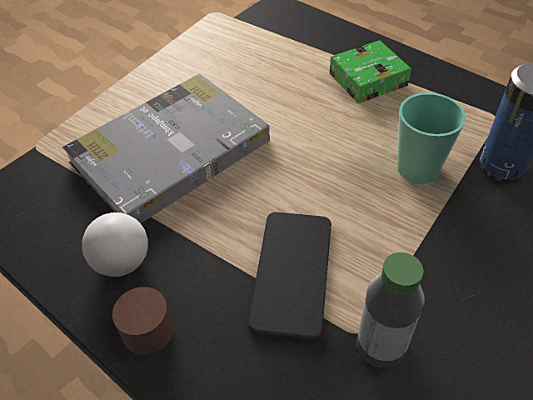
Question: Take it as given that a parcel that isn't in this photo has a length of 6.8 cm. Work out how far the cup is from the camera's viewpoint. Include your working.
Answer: Physical span ≈ 10.1 cm
Edge pixels: (401, 176), (442, 95)
Span in pixels = √((442 − 401)² + (176 − 95)²) = 91 px
Focal length ≈ 560 px
Distance = focal length × physical span ÷ span in pixels = 560 × 10.1 ÷ 91 = 62.2 cm
